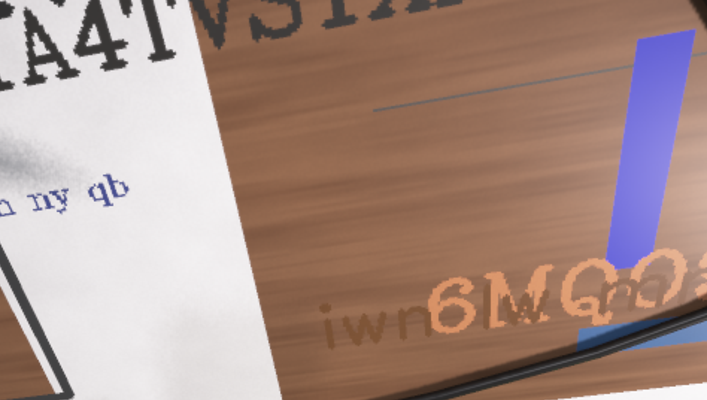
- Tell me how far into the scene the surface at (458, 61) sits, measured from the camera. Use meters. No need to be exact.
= 0.12
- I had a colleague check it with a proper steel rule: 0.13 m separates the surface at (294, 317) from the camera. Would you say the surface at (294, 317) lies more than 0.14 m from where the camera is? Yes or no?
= No.
